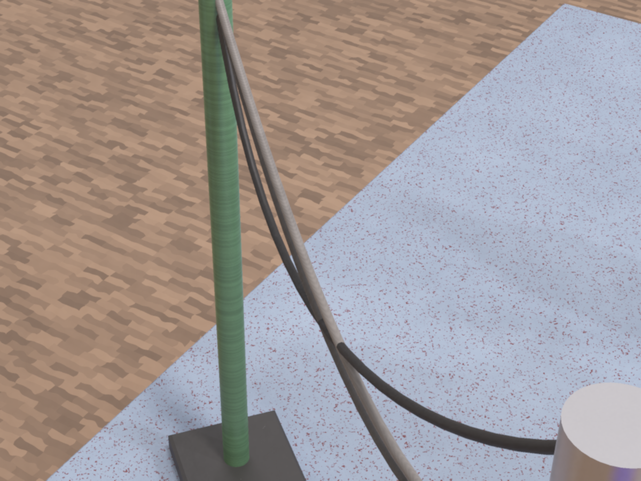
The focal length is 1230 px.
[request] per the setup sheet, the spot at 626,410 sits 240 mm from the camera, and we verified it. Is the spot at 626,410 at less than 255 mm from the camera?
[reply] Yes.
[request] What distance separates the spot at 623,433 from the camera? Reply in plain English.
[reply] 235 mm.
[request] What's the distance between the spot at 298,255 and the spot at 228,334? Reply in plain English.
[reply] 163 mm
